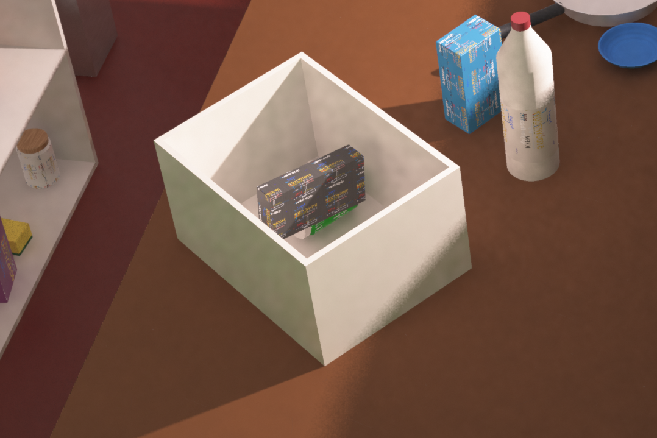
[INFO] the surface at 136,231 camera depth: 4.69 m
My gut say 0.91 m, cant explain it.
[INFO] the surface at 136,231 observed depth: 4.69 m
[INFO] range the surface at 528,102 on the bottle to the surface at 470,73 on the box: 0.17 m
